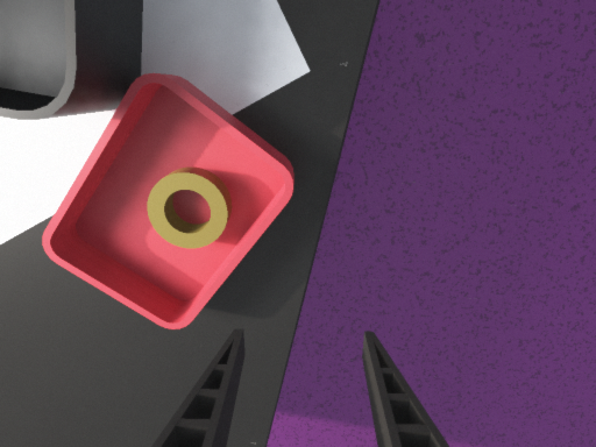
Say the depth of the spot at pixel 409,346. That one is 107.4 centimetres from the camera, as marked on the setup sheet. 107.4 centimetres
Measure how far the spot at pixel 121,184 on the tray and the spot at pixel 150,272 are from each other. 7.2 centimetres
